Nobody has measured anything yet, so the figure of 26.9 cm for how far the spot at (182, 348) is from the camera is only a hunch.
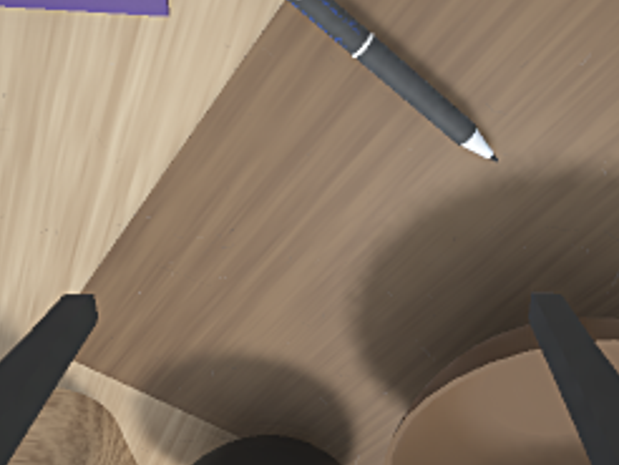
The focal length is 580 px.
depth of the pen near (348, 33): 19 cm
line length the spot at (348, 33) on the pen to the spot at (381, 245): 10.4 cm
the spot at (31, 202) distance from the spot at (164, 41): 10.6 cm
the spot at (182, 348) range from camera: 32 cm
